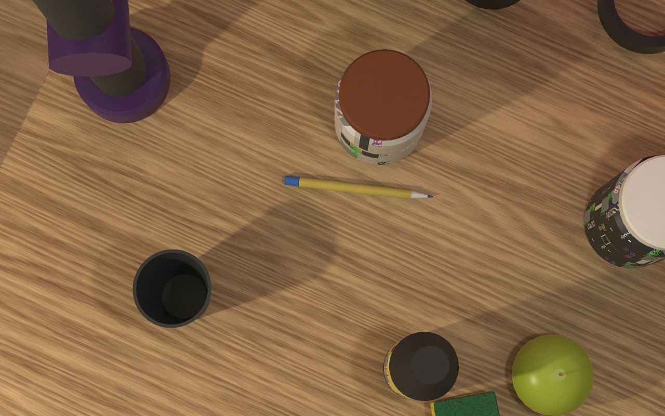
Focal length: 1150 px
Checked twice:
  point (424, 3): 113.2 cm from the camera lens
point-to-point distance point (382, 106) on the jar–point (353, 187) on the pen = 11.8 cm.
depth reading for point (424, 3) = 113.2 cm.
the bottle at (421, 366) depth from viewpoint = 90.5 cm.
